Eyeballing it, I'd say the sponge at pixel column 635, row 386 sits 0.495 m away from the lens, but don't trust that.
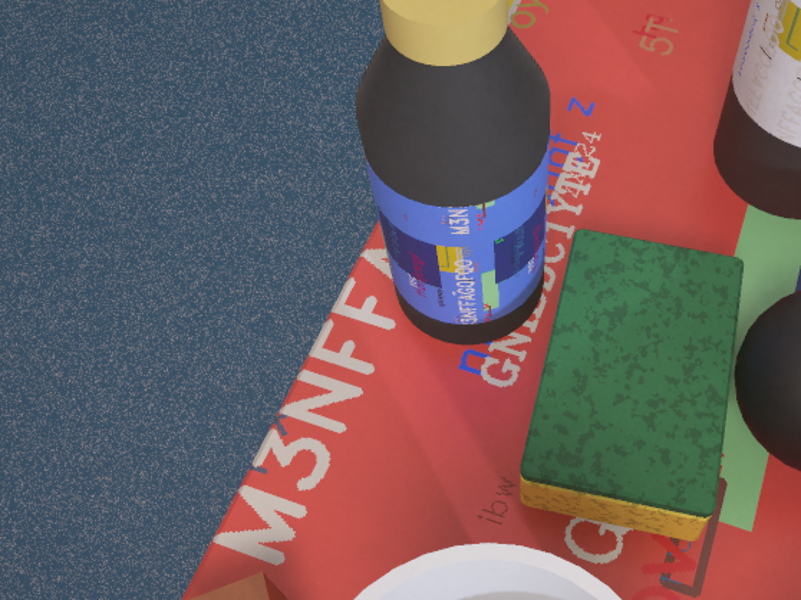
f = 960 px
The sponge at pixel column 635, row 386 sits 0.281 m from the camera.
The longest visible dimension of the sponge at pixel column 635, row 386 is 0.088 m.
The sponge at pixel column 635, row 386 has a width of 0.055 m.
